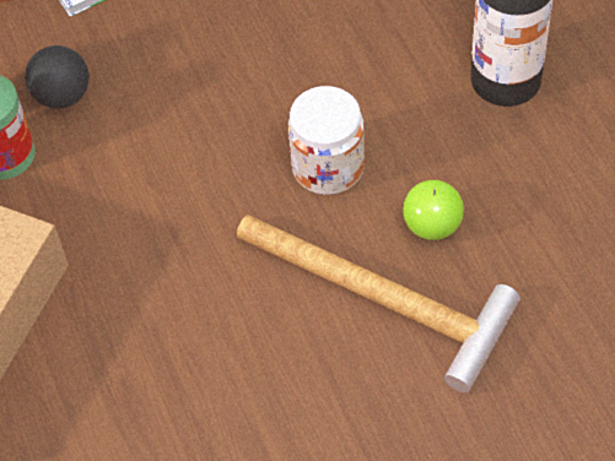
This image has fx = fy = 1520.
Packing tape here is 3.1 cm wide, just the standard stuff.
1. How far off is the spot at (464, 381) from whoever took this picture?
140 cm
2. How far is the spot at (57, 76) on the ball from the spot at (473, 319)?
50 cm
